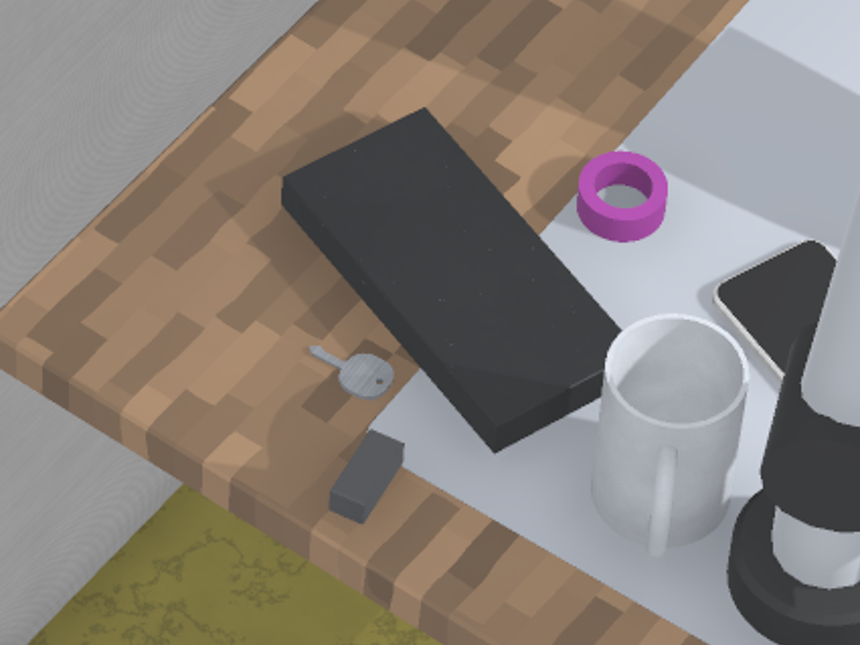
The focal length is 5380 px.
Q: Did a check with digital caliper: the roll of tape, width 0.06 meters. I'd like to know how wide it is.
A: 0.06 meters.
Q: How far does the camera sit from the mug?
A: 3.39 meters.
